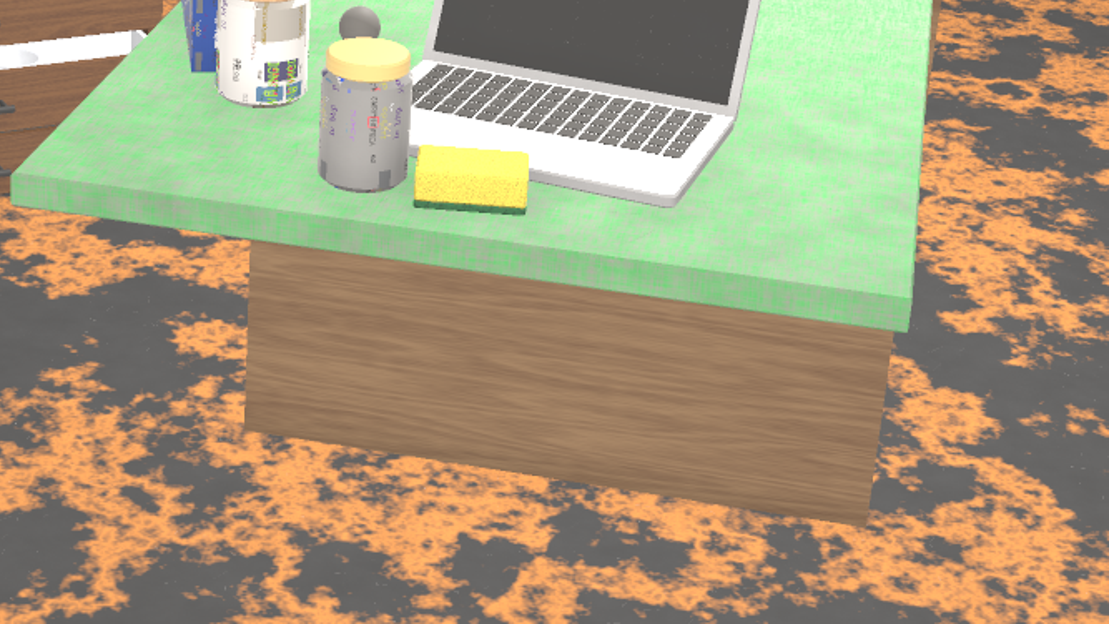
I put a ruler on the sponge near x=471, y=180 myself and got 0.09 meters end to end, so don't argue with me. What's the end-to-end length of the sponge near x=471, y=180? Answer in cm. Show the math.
True size = 9.0 cm (from the question)
Answer: 9.0 cm
